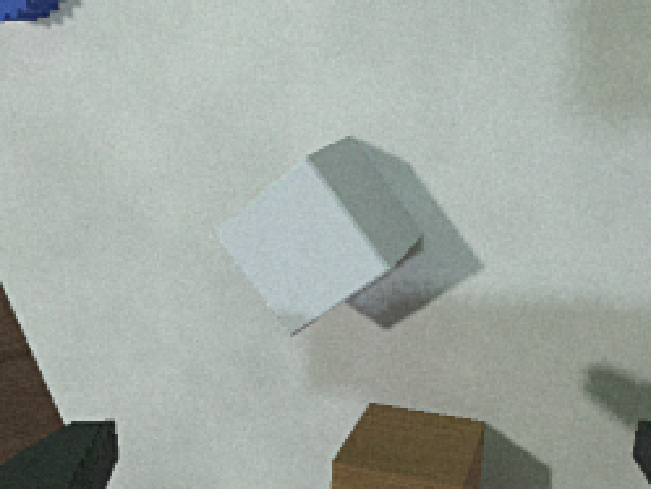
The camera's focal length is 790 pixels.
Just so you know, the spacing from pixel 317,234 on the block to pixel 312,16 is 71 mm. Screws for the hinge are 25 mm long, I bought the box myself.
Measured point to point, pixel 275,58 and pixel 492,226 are 87 mm apart.
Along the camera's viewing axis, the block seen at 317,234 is 223 mm out.
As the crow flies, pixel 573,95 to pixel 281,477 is 175 mm.
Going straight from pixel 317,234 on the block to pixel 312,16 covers 71 mm.
